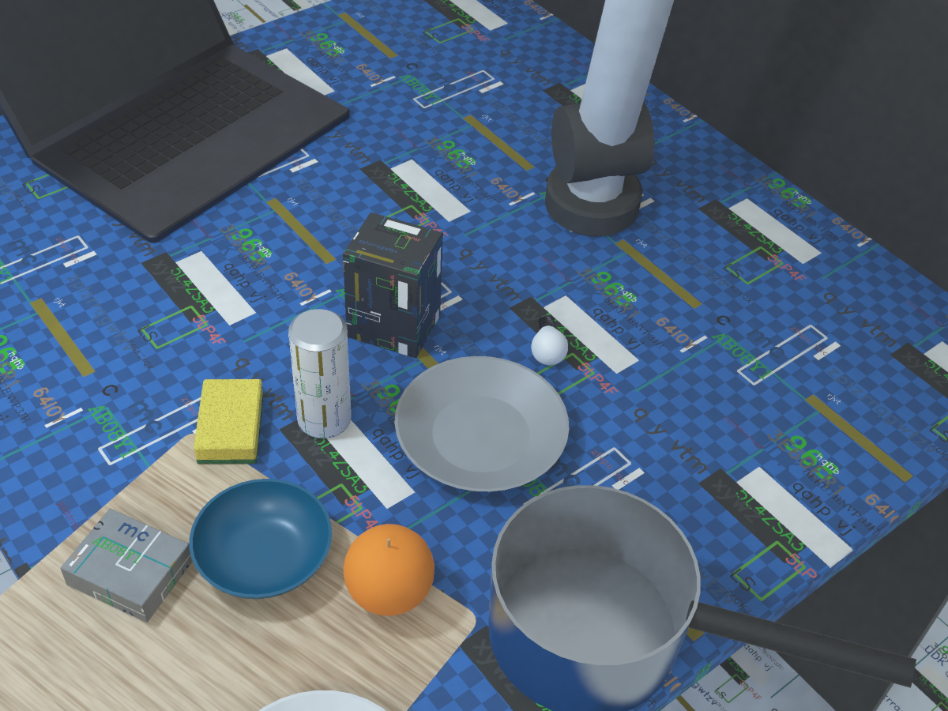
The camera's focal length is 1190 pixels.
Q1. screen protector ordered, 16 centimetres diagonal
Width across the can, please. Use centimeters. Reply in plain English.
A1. Measured across, the can comes to 5.1 centimetres.

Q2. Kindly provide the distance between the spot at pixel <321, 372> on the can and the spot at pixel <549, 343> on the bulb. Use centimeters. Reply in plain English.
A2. The Euclidean distance from the spot at pixel <321, 372> on the can to the spot at pixel <549, 343> on the bulb measures 25.4 centimetres.

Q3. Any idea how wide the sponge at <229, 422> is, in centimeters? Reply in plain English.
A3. The sponge at <229, 422> measures 6 centimetres across.

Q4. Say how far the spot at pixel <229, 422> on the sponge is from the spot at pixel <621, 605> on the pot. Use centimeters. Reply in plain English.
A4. The Euclidean distance from the spot at pixel <229, 422> on the sponge to the spot at pixel <621, 605> on the pot measures 40.7 centimetres.

